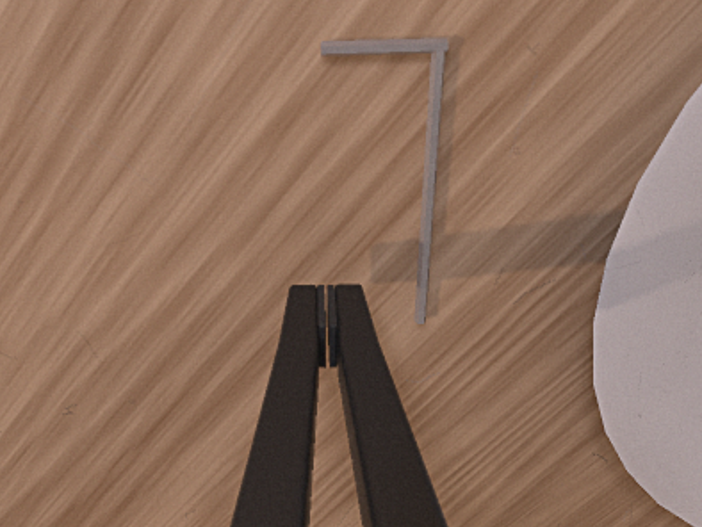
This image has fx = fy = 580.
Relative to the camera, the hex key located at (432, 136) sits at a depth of 150mm.
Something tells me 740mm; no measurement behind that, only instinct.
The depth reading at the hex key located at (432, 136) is 150mm.
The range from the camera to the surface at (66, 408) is 190mm.
